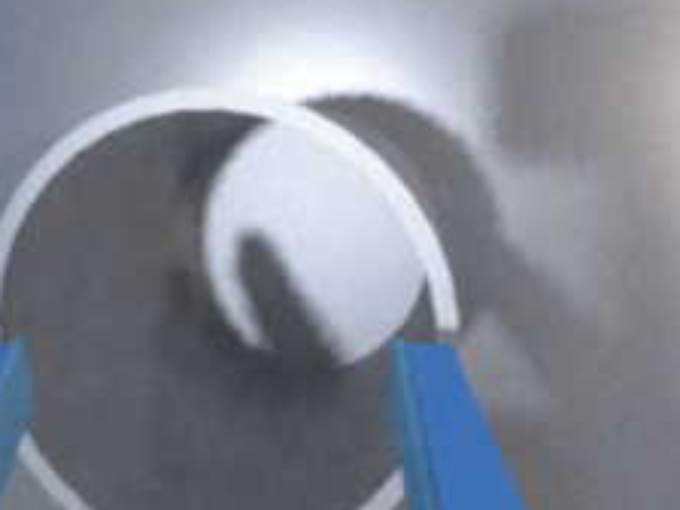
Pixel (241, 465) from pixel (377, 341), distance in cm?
6.8 cm
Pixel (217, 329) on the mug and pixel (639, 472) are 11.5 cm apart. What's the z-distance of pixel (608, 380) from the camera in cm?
21.9 cm
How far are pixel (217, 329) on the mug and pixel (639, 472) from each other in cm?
11.5 cm
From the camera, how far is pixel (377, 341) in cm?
21.9 cm
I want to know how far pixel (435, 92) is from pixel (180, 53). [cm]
7 cm
